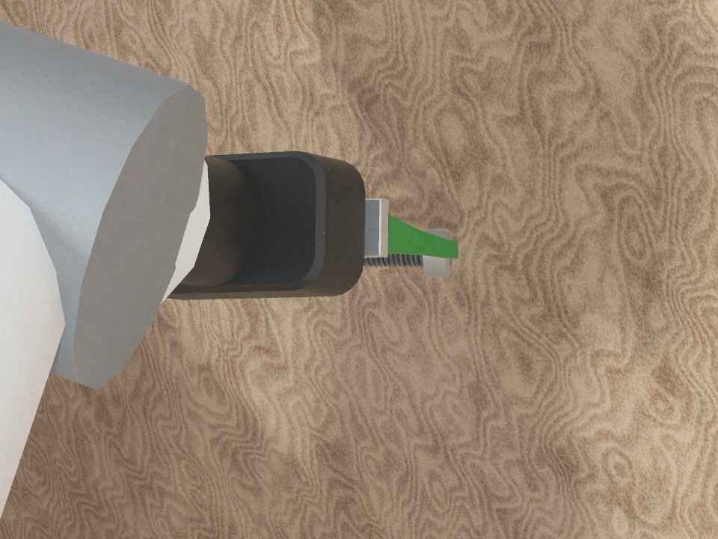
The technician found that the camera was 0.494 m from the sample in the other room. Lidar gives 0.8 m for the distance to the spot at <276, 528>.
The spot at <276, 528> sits 0.8 m from the camera.
